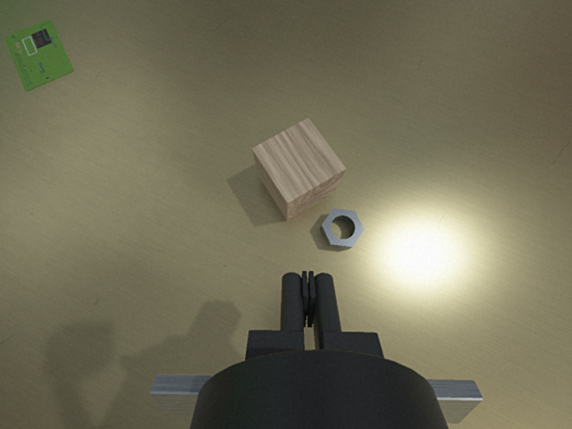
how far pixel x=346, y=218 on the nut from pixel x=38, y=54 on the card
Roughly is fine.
Roughly 38 cm.
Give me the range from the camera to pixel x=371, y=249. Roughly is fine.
Roughly 25 cm.
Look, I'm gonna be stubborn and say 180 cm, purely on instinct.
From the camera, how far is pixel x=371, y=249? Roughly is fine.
Roughly 25 cm.
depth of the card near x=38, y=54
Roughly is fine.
Roughly 30 cm.
